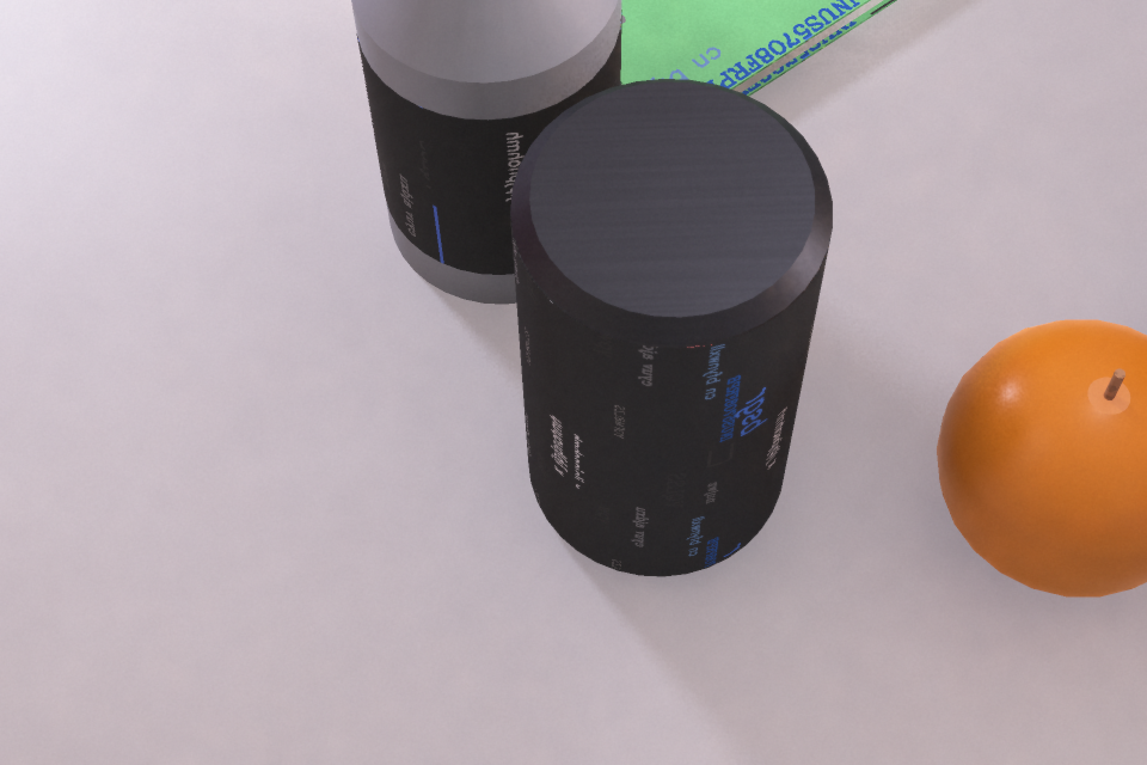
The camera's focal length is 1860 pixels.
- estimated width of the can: 6.2 cm
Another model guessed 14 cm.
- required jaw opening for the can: 6.2 cm
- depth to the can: 36.3 cm
